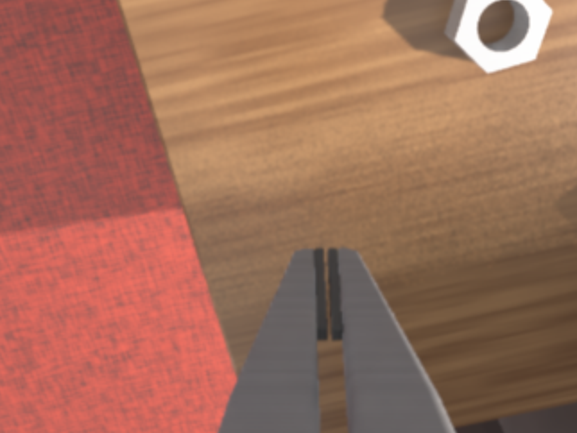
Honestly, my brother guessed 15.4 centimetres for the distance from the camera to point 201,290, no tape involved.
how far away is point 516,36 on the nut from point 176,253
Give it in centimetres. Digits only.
105.6

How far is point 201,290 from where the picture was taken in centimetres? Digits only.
127.8

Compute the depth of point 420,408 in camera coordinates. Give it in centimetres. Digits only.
11.6

